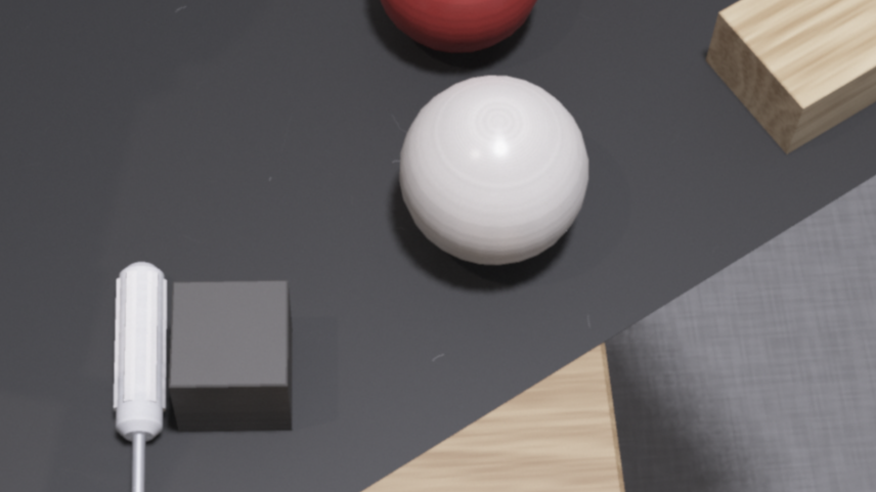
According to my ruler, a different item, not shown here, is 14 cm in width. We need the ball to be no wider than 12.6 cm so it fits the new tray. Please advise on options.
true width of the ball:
6.5 cm
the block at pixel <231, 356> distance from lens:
65 cm
